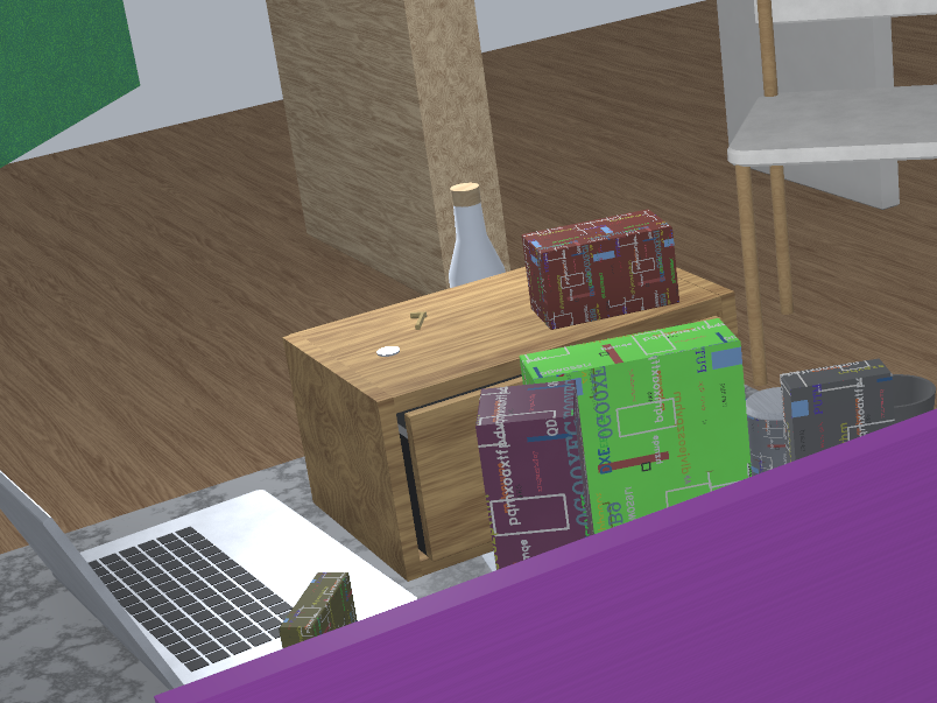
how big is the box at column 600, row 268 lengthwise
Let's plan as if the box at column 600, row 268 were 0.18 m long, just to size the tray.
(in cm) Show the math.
Distance from the camera ≈ 177.5 cm
Edges: (528, 283), (673, 254)
Size in pixels = √((673 - 528)² + (283 - 254)²) = 148 px
Focal length ≈ 1940 px
True size = distance from the camera × size in pixels / focal length = 177.5 × 148 / 1940 = 13.5 cm
